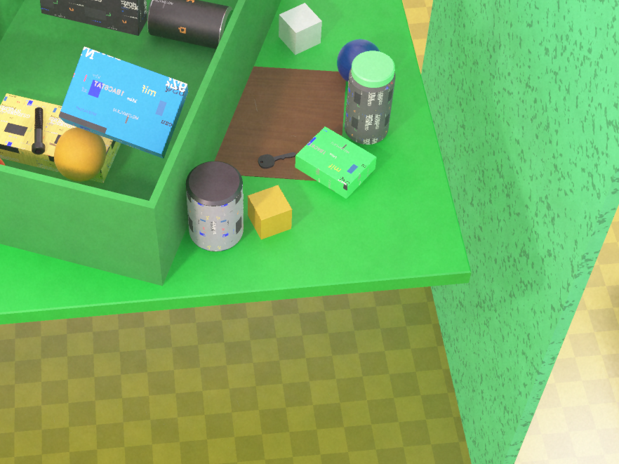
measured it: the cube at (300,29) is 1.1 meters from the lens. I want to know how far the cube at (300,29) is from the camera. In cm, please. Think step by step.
Distance = 110.0 cm (given)
So the depth is 110.0 cm.
